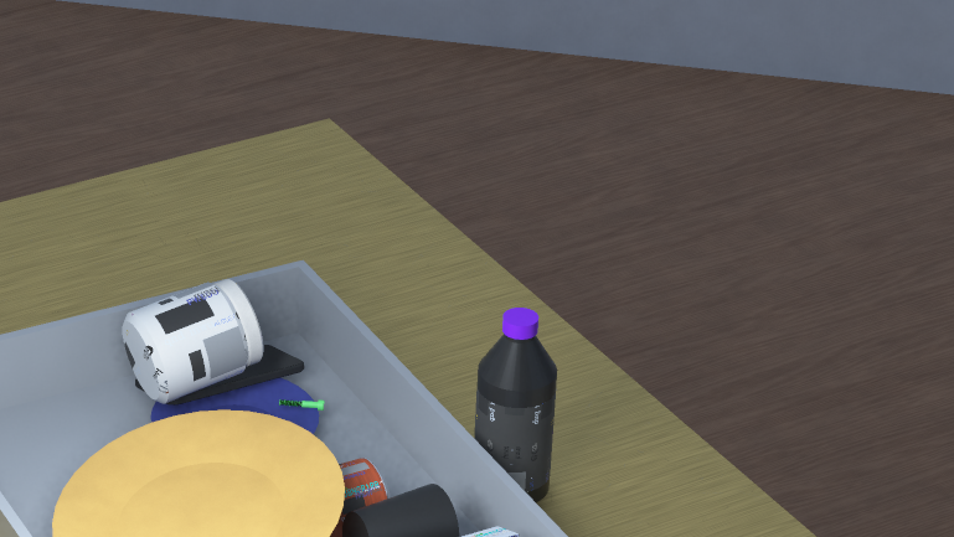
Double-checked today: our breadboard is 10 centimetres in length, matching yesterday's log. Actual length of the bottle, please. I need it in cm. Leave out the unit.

15

